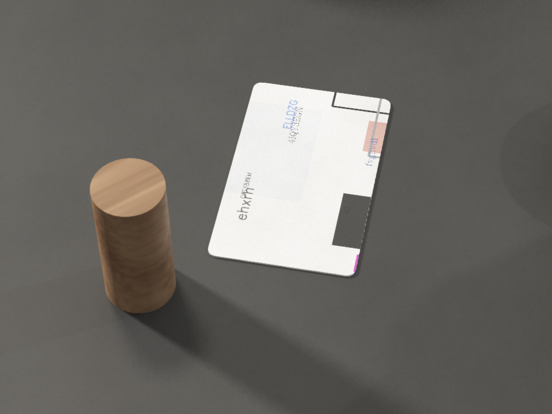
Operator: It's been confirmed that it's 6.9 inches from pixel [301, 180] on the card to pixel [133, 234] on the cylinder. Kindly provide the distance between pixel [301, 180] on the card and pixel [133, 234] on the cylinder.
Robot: 6.9 inches
